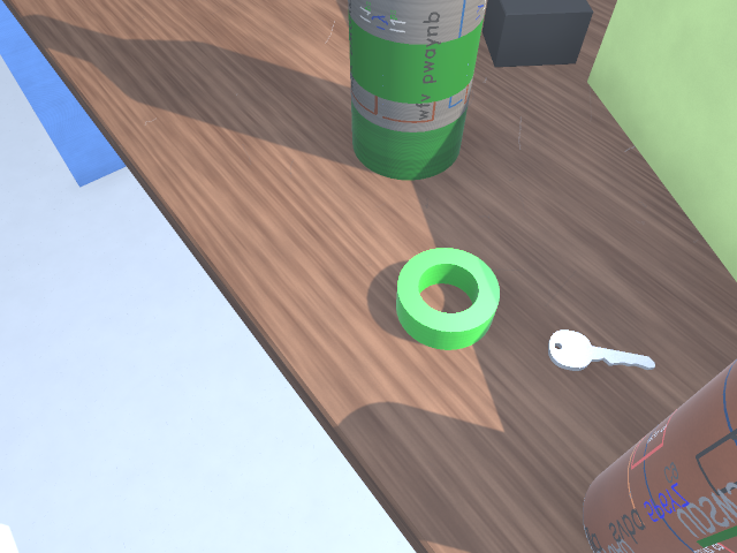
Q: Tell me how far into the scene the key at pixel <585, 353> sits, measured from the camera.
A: 28.4 centimeters.
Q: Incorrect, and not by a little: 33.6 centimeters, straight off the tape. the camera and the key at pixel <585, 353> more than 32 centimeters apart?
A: Yes.
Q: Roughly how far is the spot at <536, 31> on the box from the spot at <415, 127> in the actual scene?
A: 19.3 centimeters.
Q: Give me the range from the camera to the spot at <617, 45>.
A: 45.3 centimeters.
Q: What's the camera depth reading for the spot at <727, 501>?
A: 17.3 centimeters.
